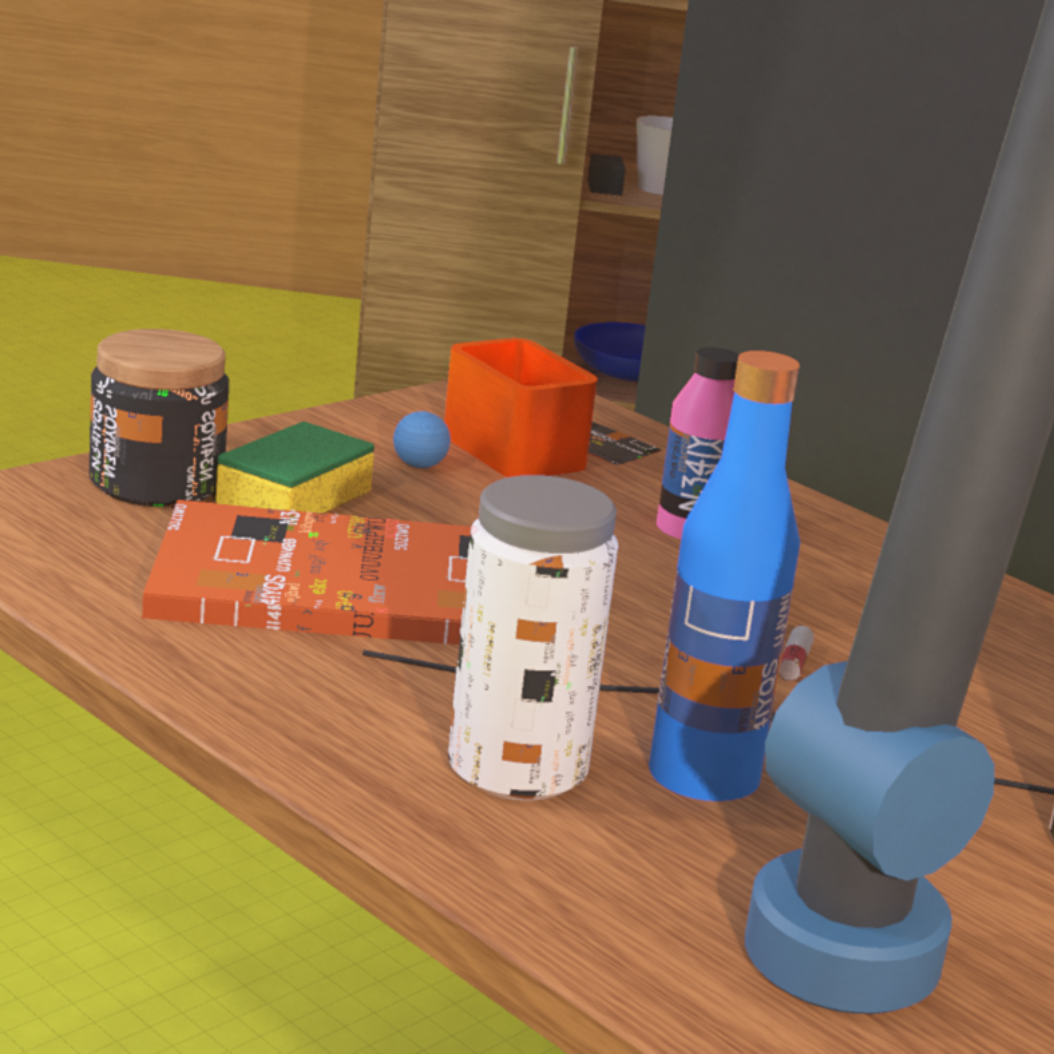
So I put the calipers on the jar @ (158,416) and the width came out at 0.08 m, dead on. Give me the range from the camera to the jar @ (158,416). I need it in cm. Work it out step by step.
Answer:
Real span = 8.0 cm (from the question)
Edge pixels: (90, 415), (226, 420)
Span in pixels = sqrt((226 - 90)^2 + (420 - 415)^2) = 136 px
Focal length: about 2070 px
Depth = focal length * real span / span in pixels = 2070 * 8.0 / 136 = 121.8 cm
